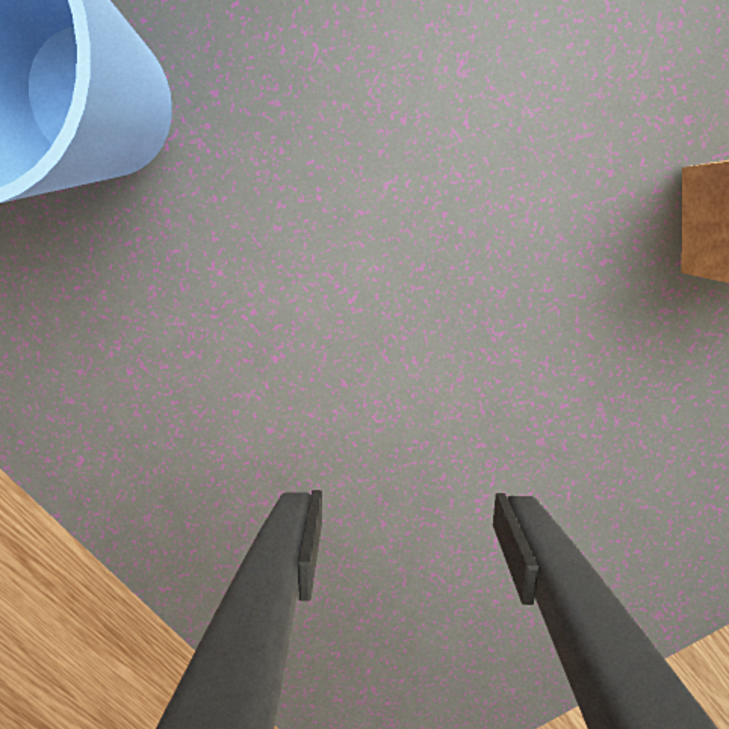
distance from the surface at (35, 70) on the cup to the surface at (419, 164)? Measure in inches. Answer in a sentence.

The vector from the surface at (35, 70) on the cup to the surface at (419, 164) has a length of 5.6 in.

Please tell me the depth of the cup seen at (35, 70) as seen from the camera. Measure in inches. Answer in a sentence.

The range from the camera to the cup seen at (35, 70) is 7 in.

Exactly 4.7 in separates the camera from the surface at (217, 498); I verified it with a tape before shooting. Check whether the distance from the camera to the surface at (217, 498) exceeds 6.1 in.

No.

